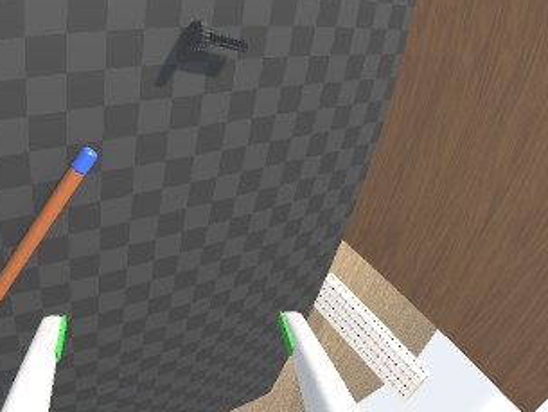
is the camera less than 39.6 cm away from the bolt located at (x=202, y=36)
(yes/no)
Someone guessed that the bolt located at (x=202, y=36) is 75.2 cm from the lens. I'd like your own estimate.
yes
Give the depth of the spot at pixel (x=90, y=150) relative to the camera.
The range from the camera to the spot at pixel (x=90, y=150) is 21.2 cm.
